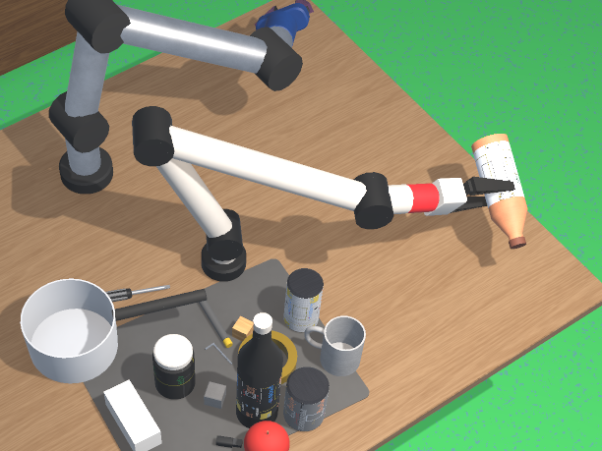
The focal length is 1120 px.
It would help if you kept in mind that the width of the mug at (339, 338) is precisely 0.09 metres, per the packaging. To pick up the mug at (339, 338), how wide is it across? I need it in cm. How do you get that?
True size ≈ 9.0 cm (given)
Answer: 9.0 cm
